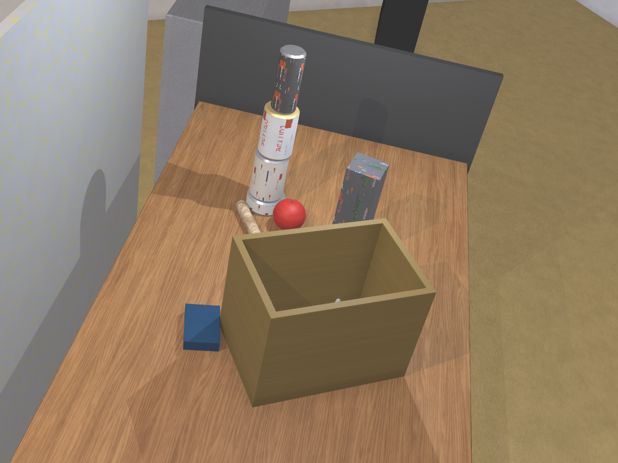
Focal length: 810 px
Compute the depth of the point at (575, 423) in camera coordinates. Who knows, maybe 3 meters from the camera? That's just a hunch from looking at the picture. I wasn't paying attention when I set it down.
2.36 meters.
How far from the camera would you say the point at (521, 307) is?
2.72 meters.
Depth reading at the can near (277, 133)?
1.67 meters.
